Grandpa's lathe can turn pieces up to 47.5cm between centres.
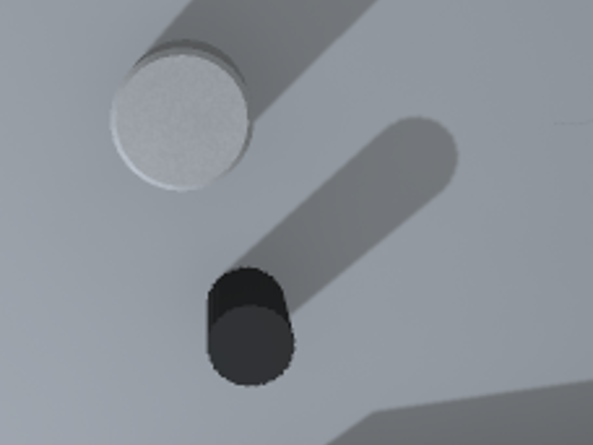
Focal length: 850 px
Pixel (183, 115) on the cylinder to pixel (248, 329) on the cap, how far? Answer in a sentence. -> My estimate is 4.4cm.
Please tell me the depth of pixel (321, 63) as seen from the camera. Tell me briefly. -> Close to 17.7cm.
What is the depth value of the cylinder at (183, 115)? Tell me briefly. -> 15.2cm, roughly.
